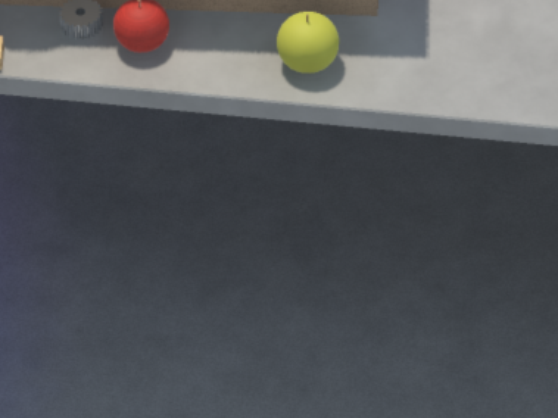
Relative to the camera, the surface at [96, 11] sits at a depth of 2.46 m.
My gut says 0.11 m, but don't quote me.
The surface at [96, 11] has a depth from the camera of 2.46 m.
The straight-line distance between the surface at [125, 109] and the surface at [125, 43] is 0.98 m.
